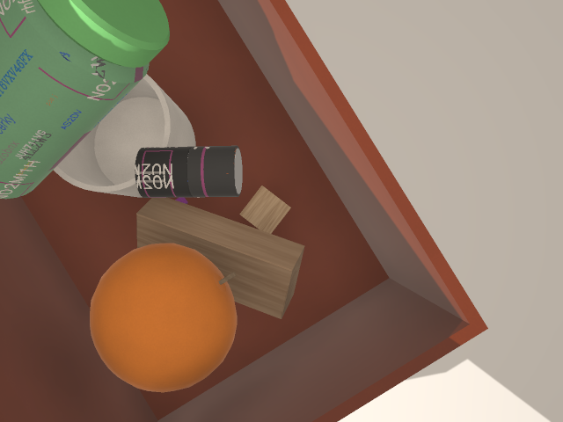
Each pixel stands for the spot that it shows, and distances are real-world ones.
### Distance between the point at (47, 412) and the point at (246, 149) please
21 centimetres

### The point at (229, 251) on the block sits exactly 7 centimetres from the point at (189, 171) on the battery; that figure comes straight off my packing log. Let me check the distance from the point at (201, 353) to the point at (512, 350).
22 centimetres

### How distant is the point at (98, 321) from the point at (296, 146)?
17 centimetres

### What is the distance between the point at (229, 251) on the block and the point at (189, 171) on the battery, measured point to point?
7 centimetres

